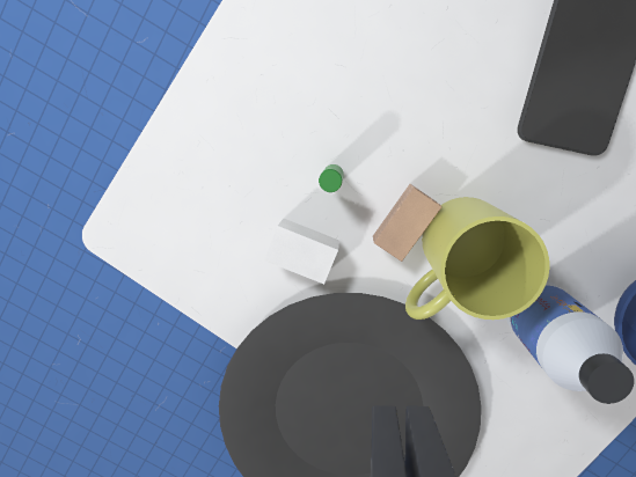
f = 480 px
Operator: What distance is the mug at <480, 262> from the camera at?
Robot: roughly 0.425 m
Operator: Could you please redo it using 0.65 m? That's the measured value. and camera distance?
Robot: 0.65 m
